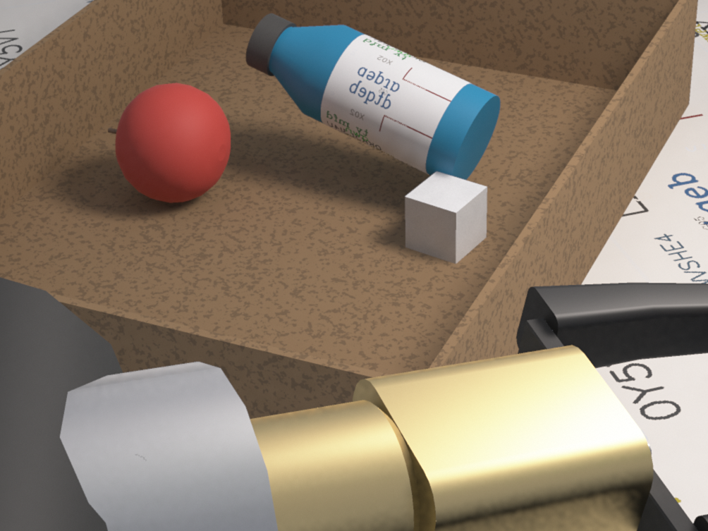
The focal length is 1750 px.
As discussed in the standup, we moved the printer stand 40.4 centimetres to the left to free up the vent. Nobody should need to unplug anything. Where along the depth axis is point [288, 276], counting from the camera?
It's about 84.9 centimetres away.

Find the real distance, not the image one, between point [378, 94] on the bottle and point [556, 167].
Around 11.9 centimetres, point to point.

